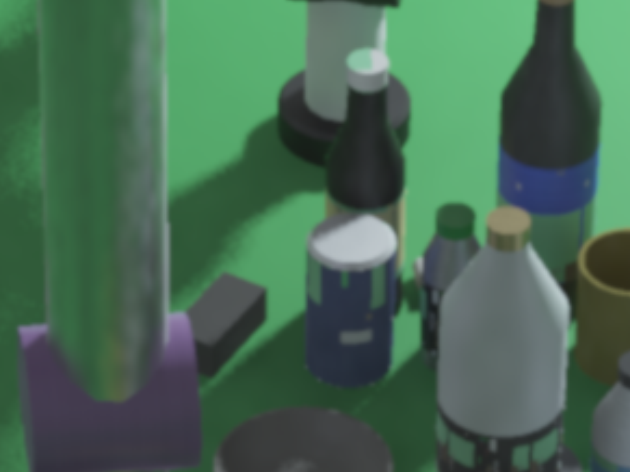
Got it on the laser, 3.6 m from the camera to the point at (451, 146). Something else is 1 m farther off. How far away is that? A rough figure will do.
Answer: That would be 4.6 m.
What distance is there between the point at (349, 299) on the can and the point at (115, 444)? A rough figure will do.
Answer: 0.3 m
